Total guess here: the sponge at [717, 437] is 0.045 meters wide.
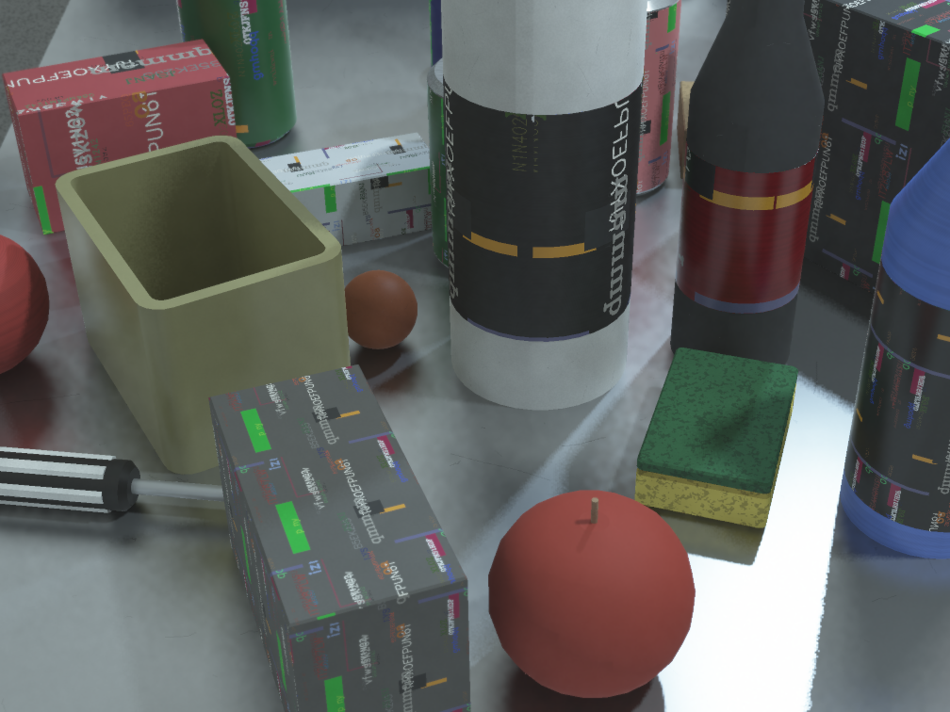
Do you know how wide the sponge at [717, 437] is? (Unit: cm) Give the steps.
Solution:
Distance ~ 61.6 cm
Edges: (650, 422), (783, 448)
Size in the image = sqrt((783 - 650)**2 + (448 - 422)**2) = 136 px
Focal length ~ 1410 px
True size = distance * size in the image / focal length = 61.6 * 136 / 1410 = 5.9 cm
